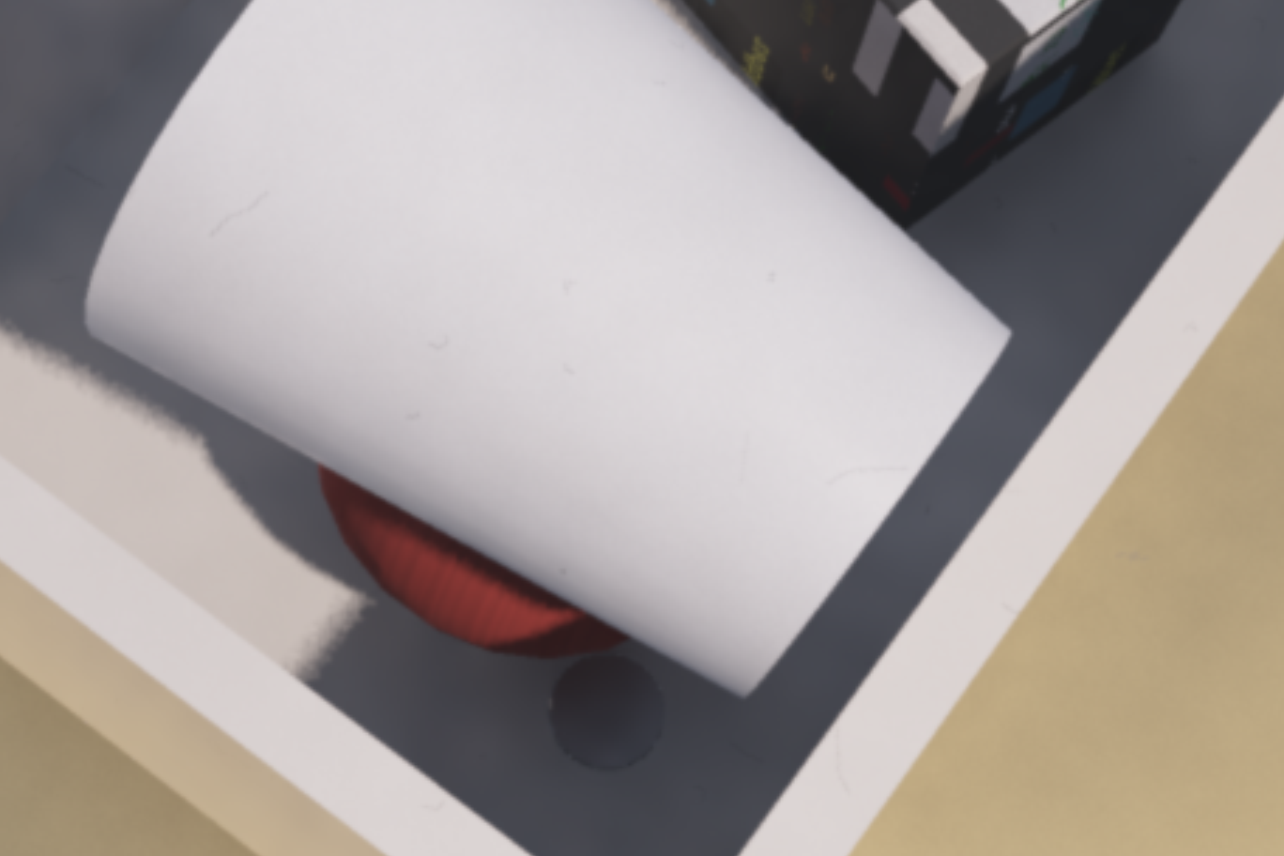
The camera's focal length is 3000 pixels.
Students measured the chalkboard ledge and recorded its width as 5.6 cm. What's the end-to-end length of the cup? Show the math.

Distance from the camera ≈ 38.8 cm
Edge pixels: (222, 41), (881, 520)
Size in the image = √((881 − 222)² + (520 − 41)²) = 815 px
Actual size = distance from the camera × size in the image / focal length = 38.8 × 815 / 3000 = 10.5 cm
